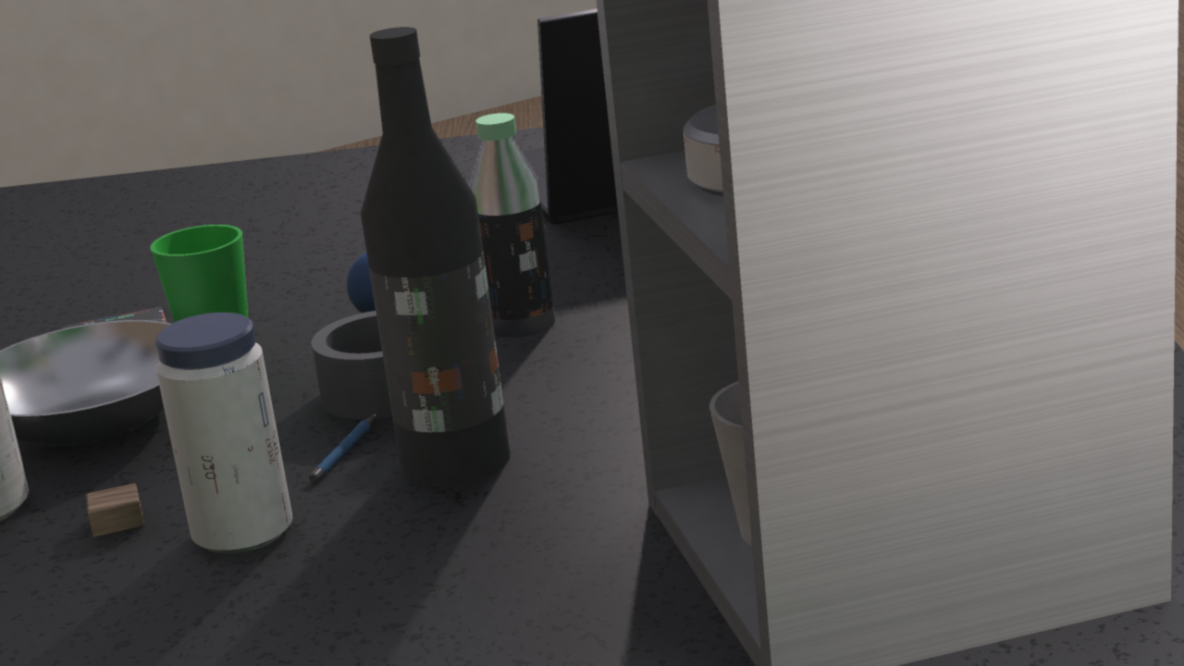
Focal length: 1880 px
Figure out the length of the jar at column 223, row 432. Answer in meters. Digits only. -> 0.15
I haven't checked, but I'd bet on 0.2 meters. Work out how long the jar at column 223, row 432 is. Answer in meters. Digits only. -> 0.15
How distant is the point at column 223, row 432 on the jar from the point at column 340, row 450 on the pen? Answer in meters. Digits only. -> 0.16
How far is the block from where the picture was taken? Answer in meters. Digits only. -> 1.24
